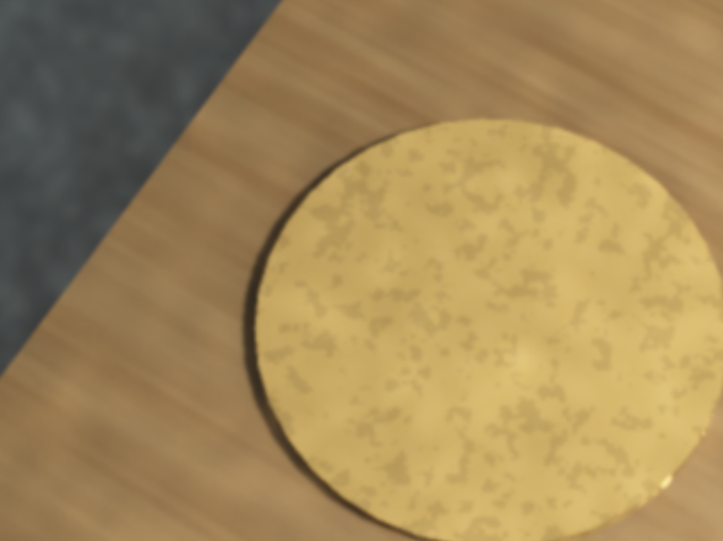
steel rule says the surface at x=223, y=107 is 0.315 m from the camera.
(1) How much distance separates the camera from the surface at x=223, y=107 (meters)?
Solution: 0.315
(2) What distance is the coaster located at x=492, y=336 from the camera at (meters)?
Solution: 0.291
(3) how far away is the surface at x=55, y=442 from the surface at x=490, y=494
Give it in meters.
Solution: 0.066
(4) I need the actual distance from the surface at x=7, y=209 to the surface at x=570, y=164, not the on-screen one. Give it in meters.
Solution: 0.09
